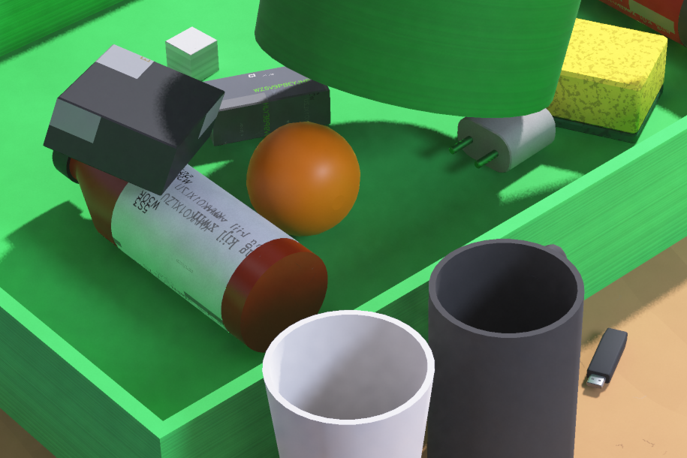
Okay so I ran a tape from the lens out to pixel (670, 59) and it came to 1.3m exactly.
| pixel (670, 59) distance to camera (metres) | 1.3 |
